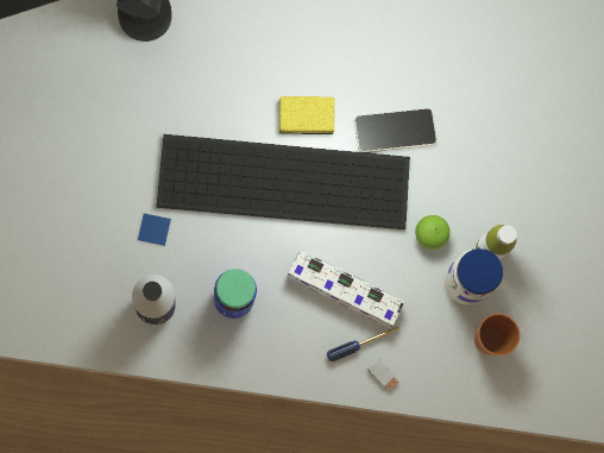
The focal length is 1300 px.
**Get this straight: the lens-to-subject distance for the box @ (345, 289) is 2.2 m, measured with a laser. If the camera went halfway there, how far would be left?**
It works out to 1.1 m.

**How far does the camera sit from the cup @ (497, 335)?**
2.24 m from the camera.

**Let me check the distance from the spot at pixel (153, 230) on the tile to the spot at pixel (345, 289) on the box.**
0.35 m

